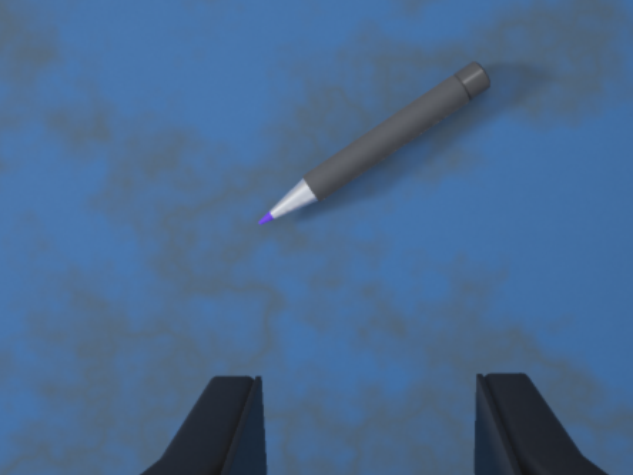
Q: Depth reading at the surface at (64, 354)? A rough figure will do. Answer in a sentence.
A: The depth is 26cm.
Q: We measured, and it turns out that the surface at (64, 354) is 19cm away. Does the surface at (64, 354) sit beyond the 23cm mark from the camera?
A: No
